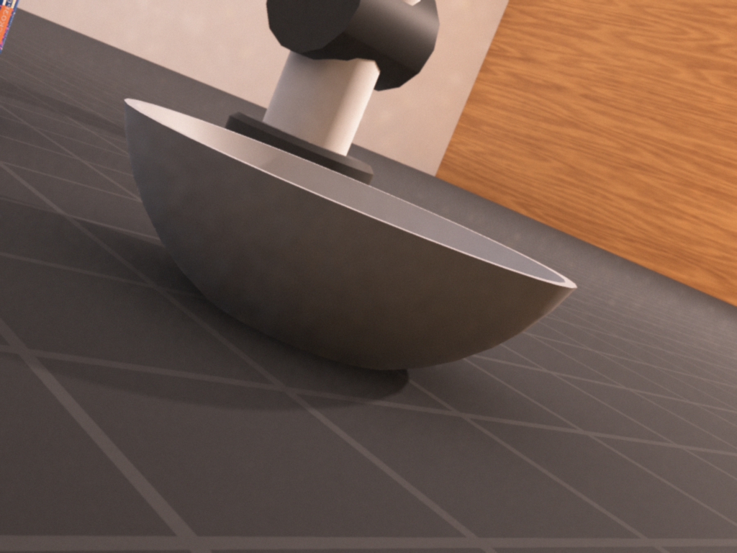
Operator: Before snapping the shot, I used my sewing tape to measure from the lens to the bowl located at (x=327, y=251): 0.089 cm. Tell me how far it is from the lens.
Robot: 0.089 cm can't be right. It looks like about 19.5 cm.
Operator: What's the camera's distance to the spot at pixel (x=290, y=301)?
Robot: The camera is 20.7 cm from the spot at pixel (x=290, y=301).
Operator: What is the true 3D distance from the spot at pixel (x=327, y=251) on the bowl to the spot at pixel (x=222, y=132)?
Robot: Around 10.3 cm.
